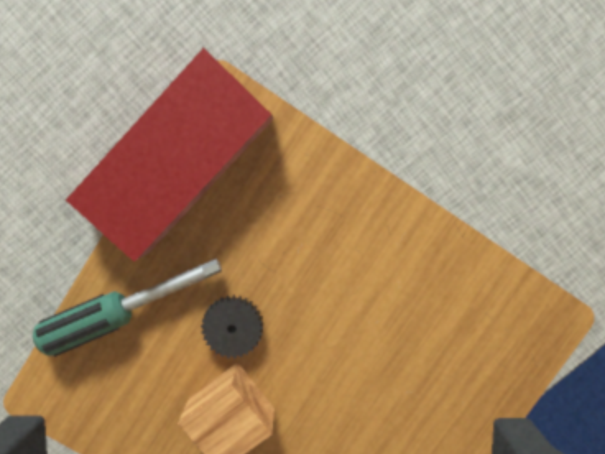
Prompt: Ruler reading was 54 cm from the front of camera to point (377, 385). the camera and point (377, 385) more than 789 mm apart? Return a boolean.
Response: false

